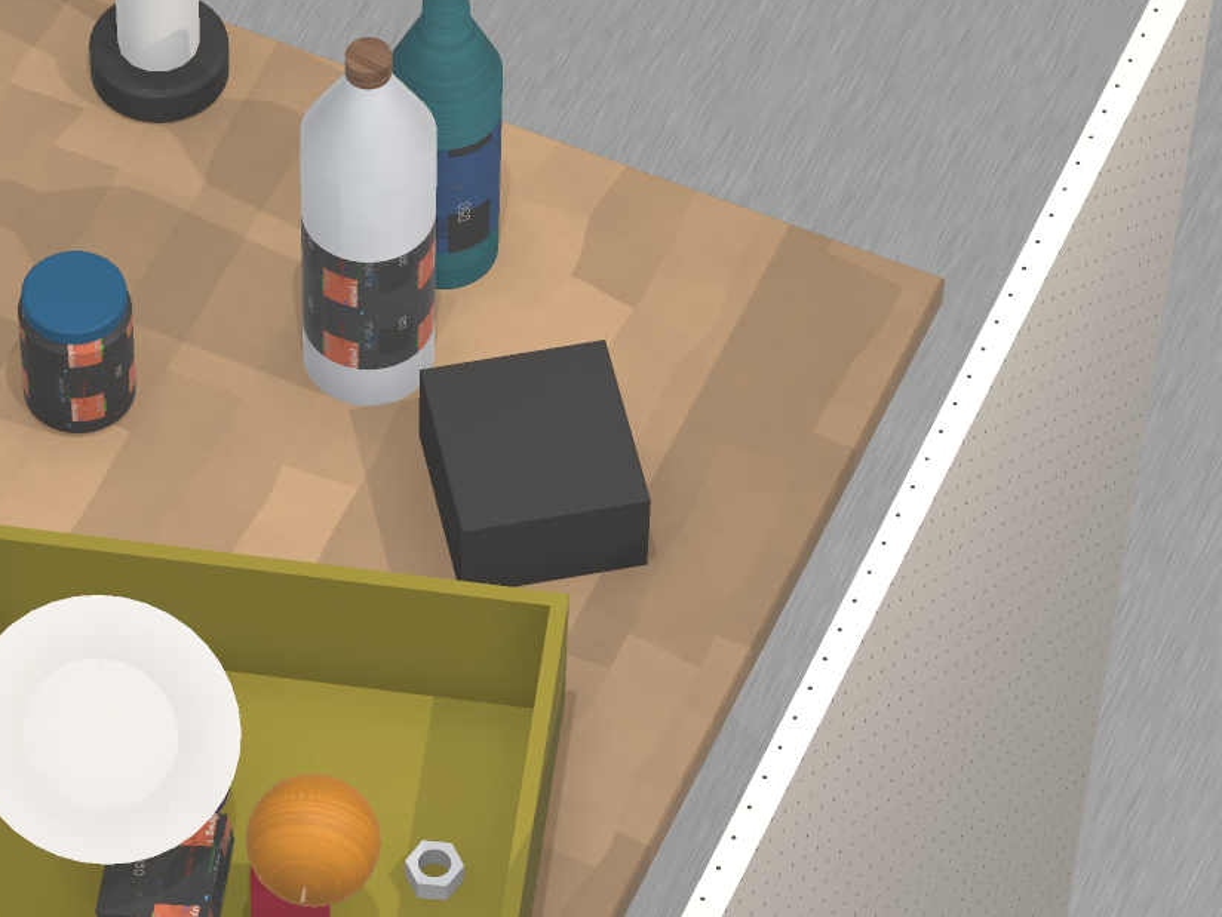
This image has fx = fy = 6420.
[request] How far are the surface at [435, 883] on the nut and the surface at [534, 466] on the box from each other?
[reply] 0.3 meters
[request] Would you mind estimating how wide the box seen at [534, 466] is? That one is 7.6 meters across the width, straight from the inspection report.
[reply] Roughly 0.13 meters. The 7.6 meters figure must have the wrong number or unit.
